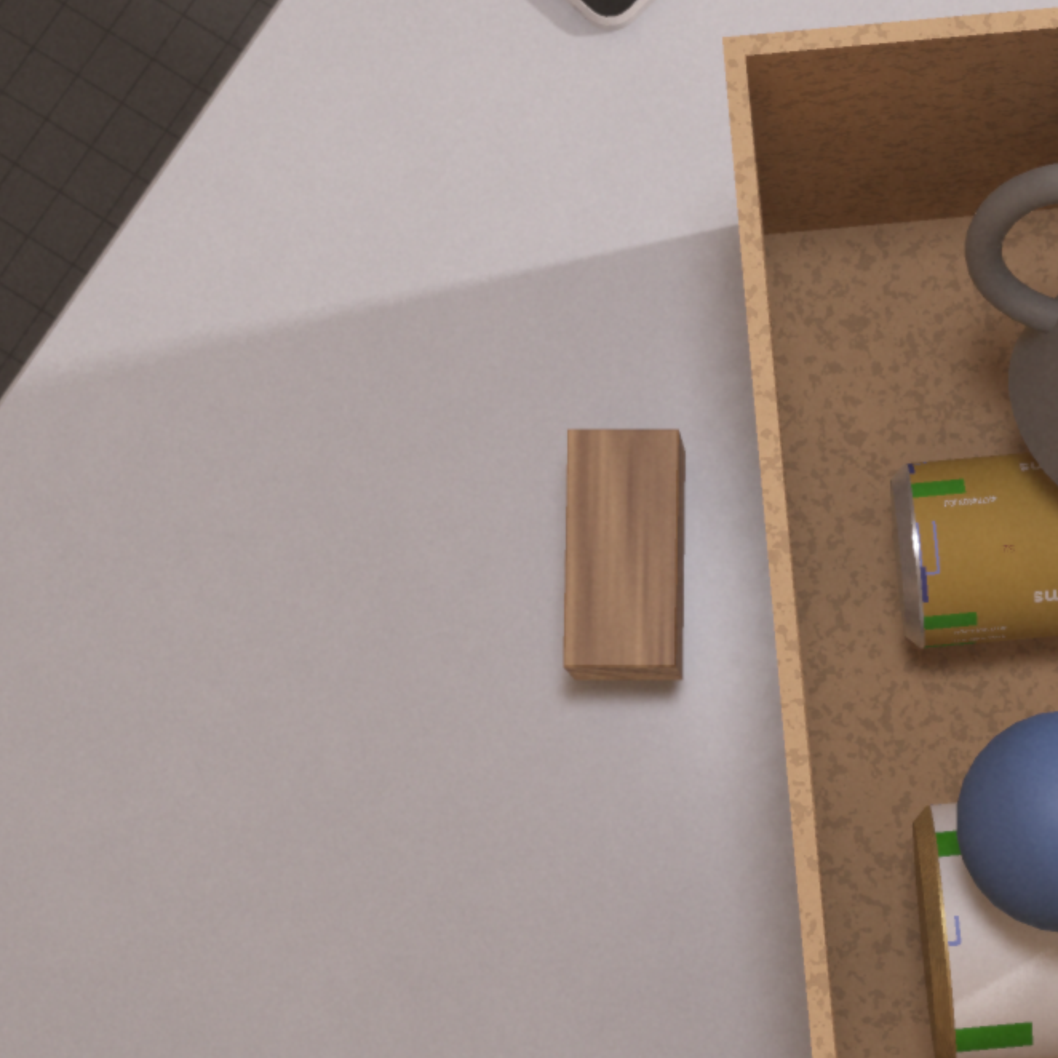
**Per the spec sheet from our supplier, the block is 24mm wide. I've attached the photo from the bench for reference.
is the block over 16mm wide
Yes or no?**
yes

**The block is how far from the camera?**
Depth: 575mm.

